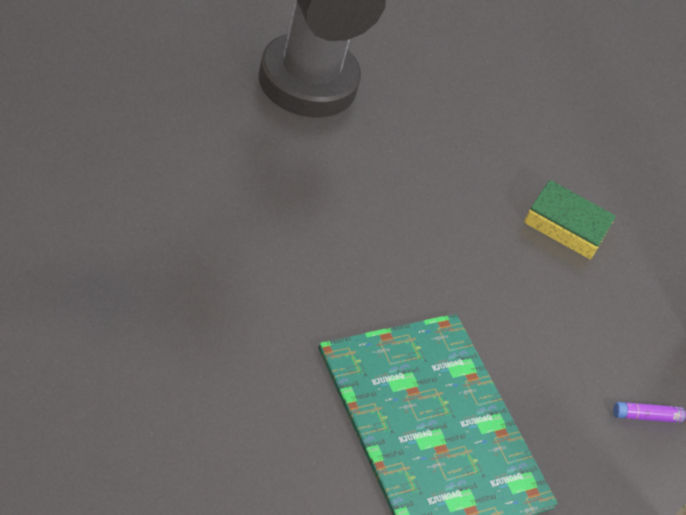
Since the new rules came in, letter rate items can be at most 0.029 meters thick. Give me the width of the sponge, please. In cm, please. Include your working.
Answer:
Depth: about 143.2 cm
Edges: (536, 200), (603, 237)
Apparent size = sqrt((603 - 536)^2 + (237 - 200)^2) = 77 px
Focal length: about 1200 px
Actual size = depth * apparent size / focal length = 143.2 * 77 / 1200 = 9.2 cm
